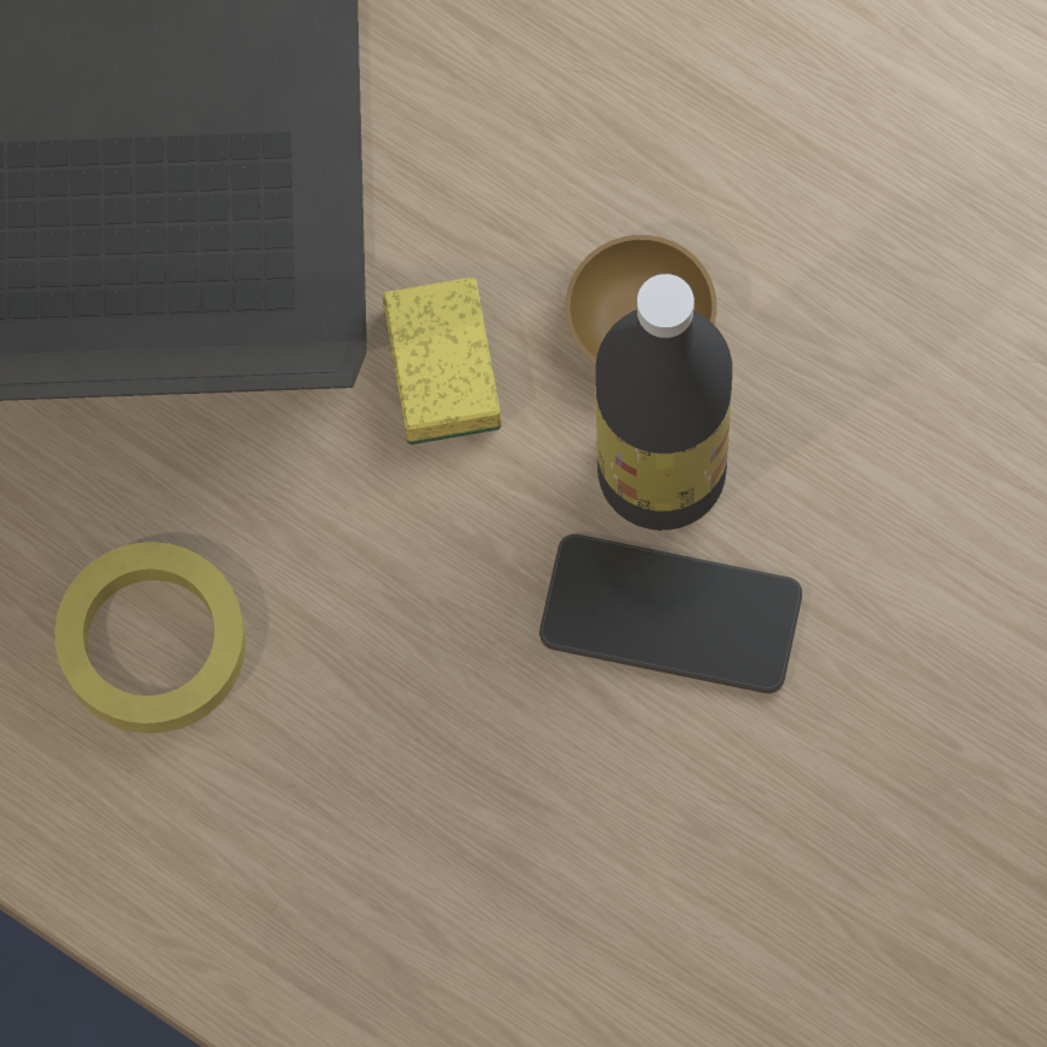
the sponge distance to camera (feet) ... 9.9
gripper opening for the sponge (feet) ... 0.2
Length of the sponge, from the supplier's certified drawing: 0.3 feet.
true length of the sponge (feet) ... 0.3
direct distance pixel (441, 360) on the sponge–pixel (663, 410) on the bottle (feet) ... 0.8
